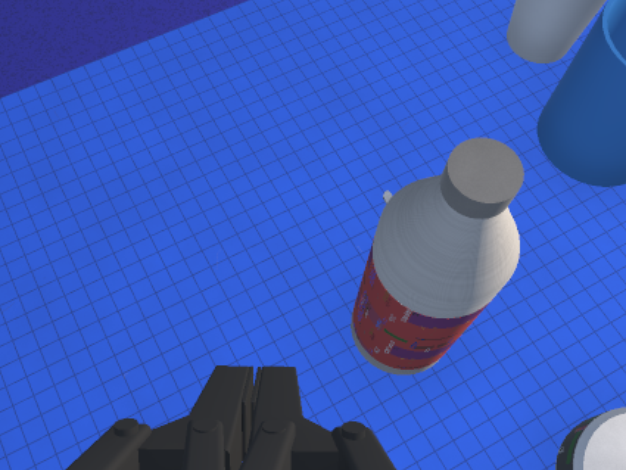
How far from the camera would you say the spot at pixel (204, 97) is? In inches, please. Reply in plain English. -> I'd estimate 19.9 inches.
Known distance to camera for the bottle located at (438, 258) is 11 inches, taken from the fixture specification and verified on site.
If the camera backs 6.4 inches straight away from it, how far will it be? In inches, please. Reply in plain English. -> It works out to 17.4 inches.
